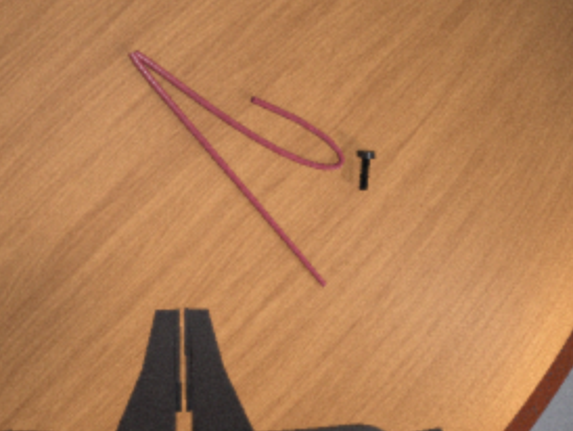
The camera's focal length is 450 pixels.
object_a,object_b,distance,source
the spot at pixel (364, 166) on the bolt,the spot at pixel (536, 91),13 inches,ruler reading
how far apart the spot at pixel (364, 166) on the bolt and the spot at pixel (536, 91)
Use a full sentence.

The distance from the spot at pixel (364, 166) on the bolt to the spot at pixel (536, 91) is 13 inches.

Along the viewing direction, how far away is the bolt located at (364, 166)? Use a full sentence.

The bolt located at (364, 166) has a depth from the camera of 14 inches.

